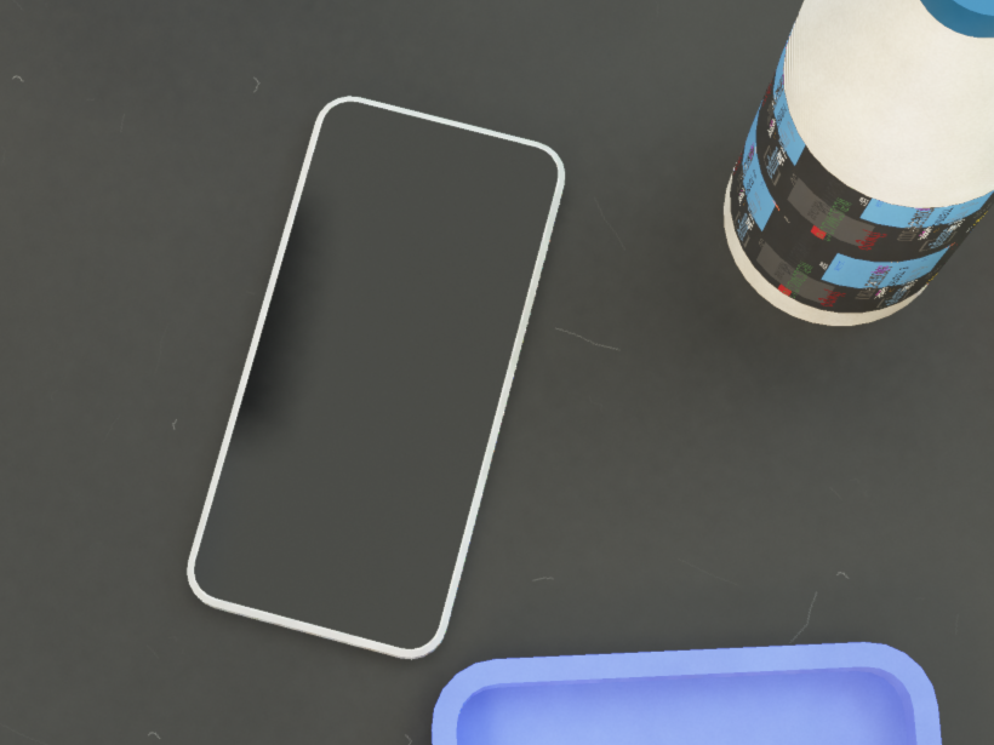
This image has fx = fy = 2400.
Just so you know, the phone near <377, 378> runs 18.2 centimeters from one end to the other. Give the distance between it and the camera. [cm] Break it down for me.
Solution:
True span = 18.2 cm, as given
Edges: (307, 633), (444, 119)
Span in the image = √((444 - 307)² + (633 - 119)²) = 532 px
Distance from the camera = focal length × true span / span in the image = 2400 × 18.2 / 532 = 82.1 cm
